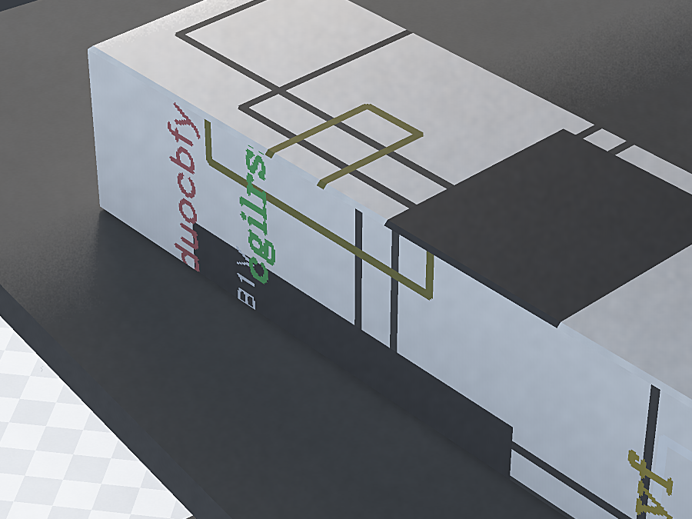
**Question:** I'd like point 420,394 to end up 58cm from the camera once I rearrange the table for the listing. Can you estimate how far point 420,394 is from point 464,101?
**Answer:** Point 464,101 and point 420,394 are 5.6cm apart.

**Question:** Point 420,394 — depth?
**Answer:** The z-distance from the camera to point 420,394 is 35.8cm.

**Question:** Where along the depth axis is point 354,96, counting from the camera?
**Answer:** The z-distance from the camera to point 354,96 is 38cm.

